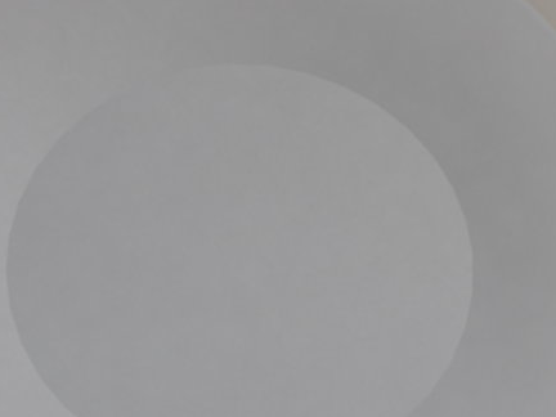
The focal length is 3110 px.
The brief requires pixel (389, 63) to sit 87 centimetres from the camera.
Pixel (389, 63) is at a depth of 100 centimetres.
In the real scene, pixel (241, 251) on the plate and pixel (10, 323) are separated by 8 centimetres, point to point.
